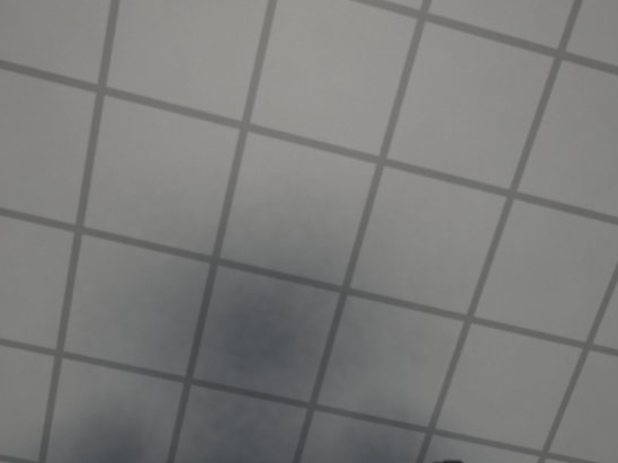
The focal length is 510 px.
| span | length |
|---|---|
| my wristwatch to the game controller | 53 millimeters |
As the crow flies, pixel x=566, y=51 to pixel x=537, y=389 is 117 millimeters.
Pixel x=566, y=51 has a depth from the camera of 162 millimeters.
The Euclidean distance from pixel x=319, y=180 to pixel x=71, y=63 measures 85 millimeters.
